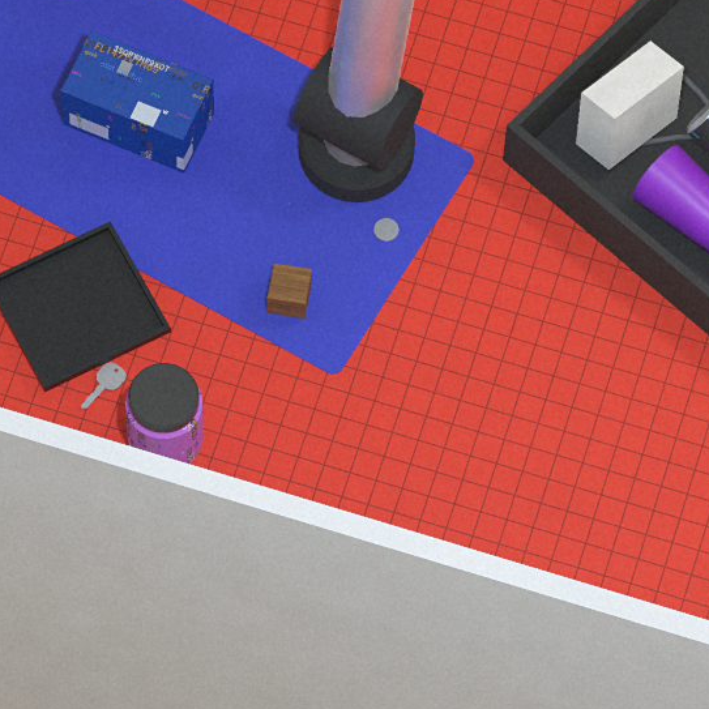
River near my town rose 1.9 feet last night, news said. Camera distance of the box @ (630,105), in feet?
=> Estimated at 14.4 feet.
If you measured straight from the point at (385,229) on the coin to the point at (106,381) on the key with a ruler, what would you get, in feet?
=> Just about 1 foot.
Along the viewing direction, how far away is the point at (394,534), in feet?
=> Its depth is about 12.7 feet.
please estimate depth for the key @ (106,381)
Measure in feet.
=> The key @ (106,381) sits about 14.3 feet away.
